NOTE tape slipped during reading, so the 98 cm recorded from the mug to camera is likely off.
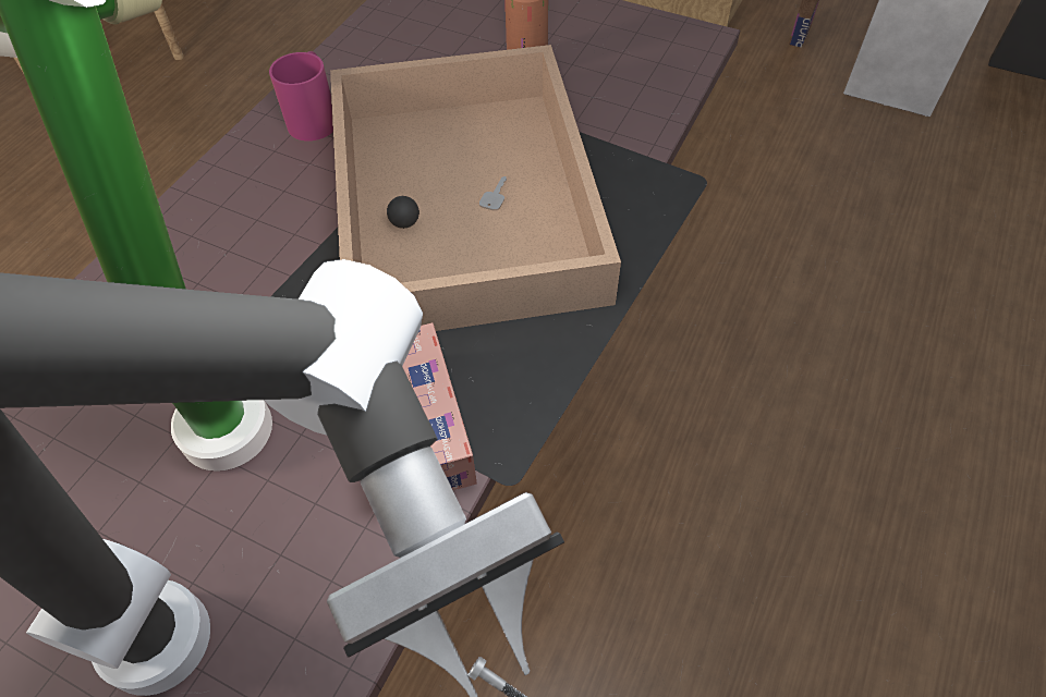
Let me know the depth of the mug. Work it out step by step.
Physical size ≈ 11.5 cm
Opposite edges: (292, 54), (315, 140)
Size in pixels = √((315 - 292)² + (140 - 54)²) = 89 px
Focal length ≈ 790 px
Depth = focal length · physical size / size in pixels = 790 · 11.5 / 89 = 102.1 cm
